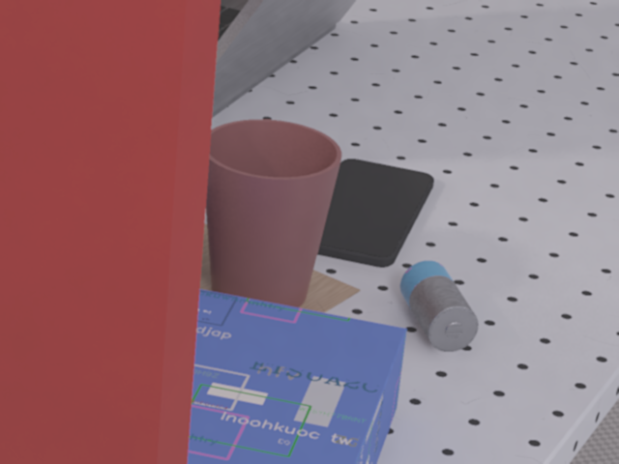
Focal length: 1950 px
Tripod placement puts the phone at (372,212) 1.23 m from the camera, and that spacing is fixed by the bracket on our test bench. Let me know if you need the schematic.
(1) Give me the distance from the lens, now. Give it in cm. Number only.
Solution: 123
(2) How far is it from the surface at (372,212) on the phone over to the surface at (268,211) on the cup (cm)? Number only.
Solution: 16.9
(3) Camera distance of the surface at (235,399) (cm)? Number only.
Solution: 93.9
